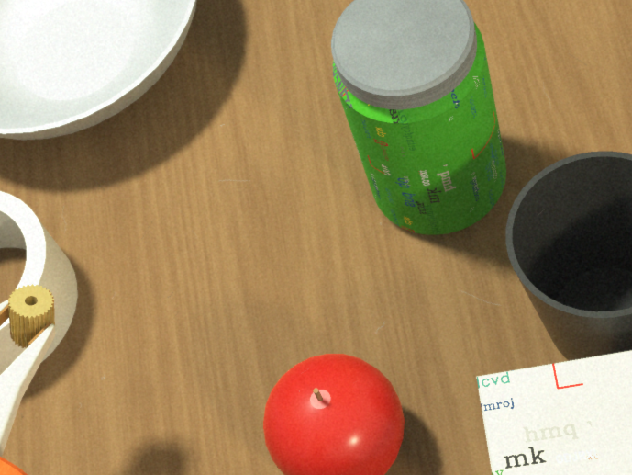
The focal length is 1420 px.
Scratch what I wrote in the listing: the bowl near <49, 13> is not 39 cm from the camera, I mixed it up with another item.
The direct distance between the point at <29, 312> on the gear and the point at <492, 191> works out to 25 cm.
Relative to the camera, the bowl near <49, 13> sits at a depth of 89.1 cm.
